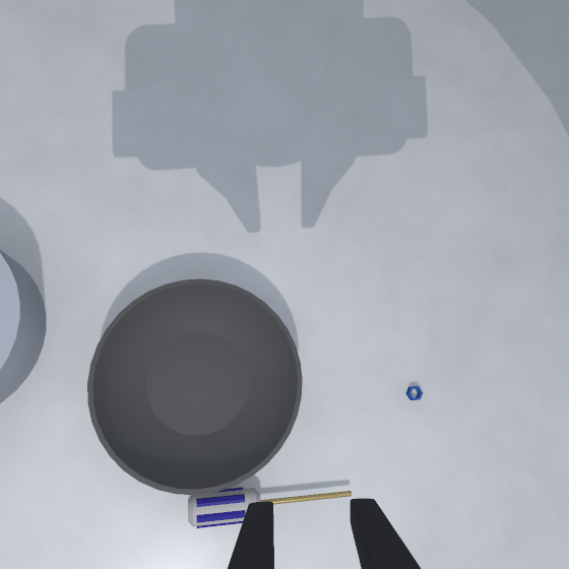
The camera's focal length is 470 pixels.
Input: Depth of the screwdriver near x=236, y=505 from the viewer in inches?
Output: 11.2
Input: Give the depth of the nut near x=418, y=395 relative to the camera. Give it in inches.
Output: 13.3
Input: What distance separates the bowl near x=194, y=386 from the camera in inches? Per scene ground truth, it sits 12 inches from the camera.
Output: 12
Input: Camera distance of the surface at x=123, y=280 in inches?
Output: 12.4
